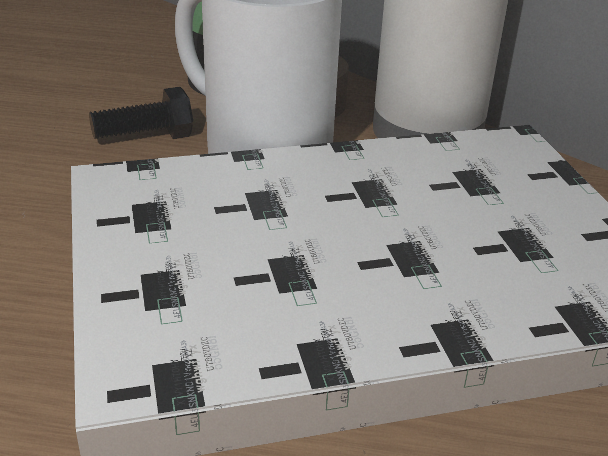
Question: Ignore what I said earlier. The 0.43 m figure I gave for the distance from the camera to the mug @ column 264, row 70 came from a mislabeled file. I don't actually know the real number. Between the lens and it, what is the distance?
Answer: 0.384 m.

